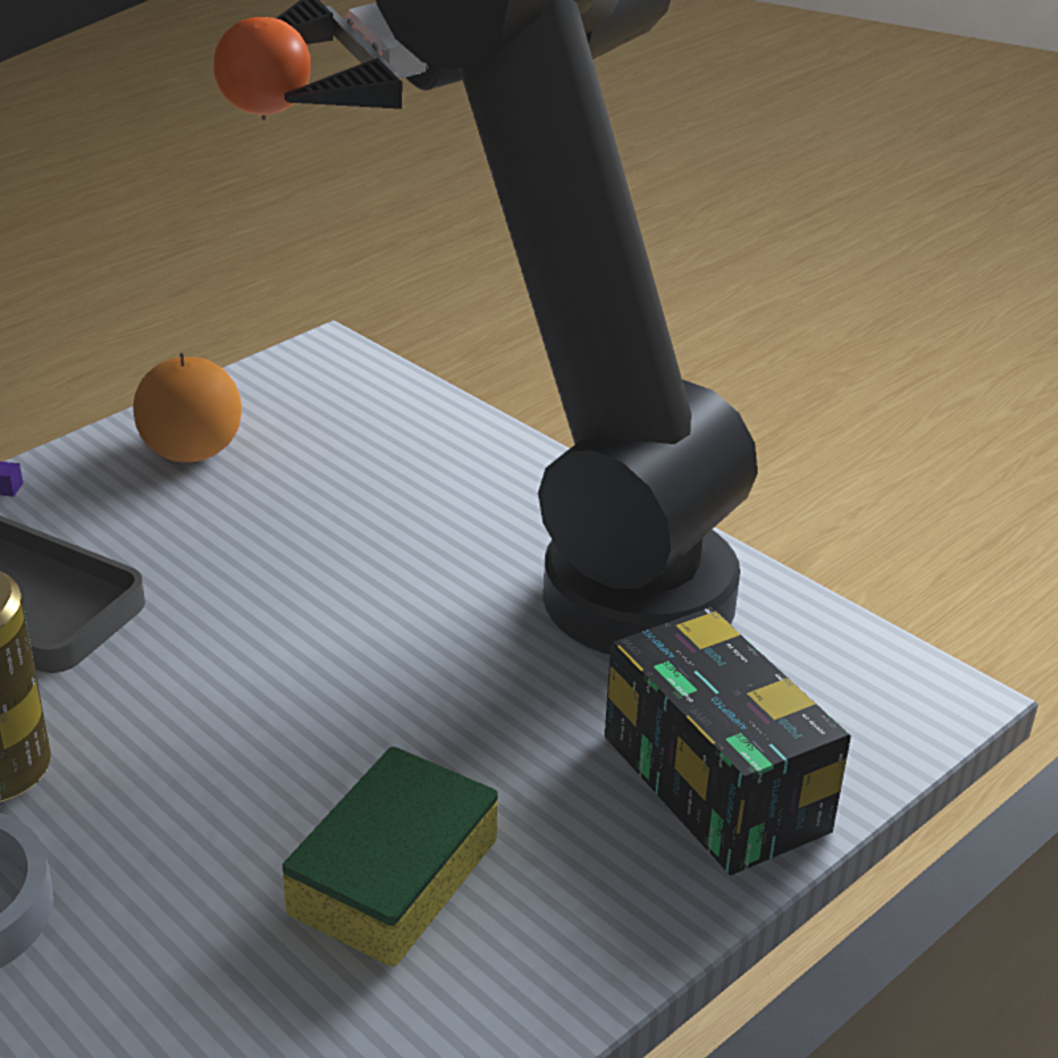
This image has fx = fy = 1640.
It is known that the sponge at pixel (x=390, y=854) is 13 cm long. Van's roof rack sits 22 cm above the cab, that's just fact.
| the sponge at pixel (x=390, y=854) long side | 13 cm |
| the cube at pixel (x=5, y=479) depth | 138 cm |
